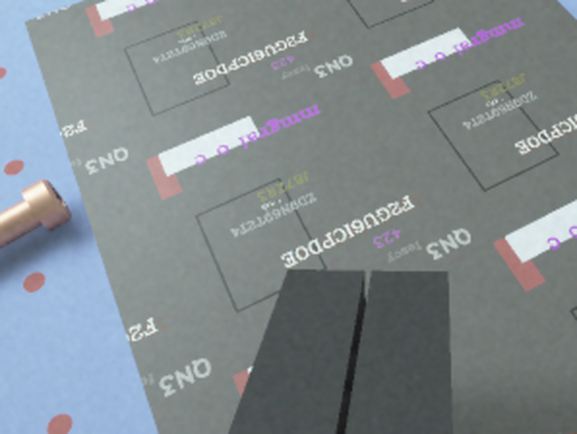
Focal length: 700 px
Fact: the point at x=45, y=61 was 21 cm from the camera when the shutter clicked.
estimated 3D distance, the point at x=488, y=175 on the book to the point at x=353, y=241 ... 4 cm.
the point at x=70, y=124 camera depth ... 20 cm.
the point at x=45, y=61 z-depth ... 21 cm.
